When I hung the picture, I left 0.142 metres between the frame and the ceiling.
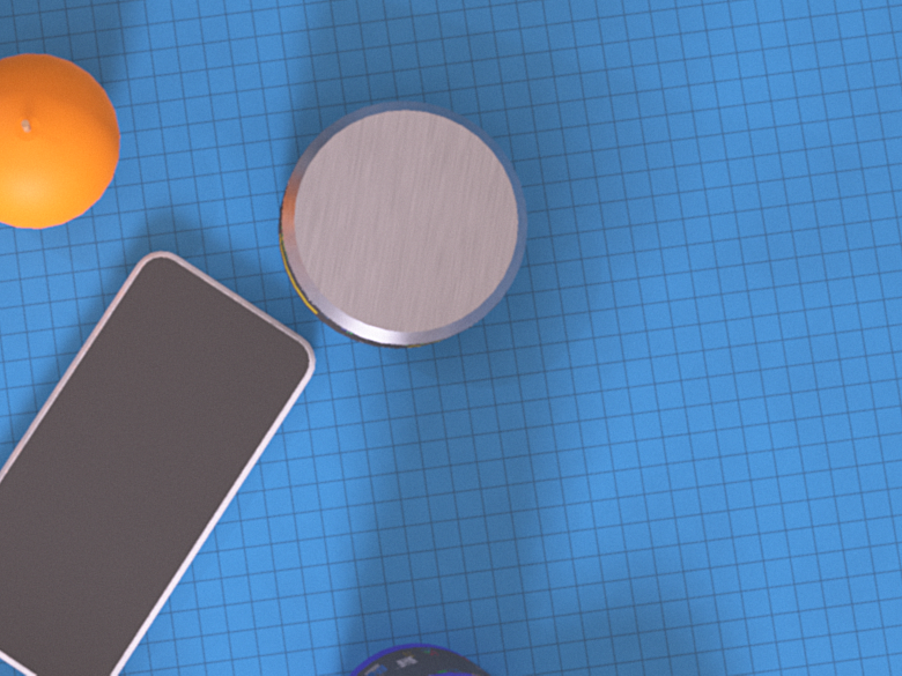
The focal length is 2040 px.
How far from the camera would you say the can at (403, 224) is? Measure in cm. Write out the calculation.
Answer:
Actual size: about 8.6 cm
Opposite edges: (313, 313), (489, 138)
Size in the image = sqrt((489 - 313)^2 + (313 - 138)^2) = 248 px
Distance = focal length * actual size / size in the image = 2040 * 8.6 / 248 = 70.7 cm
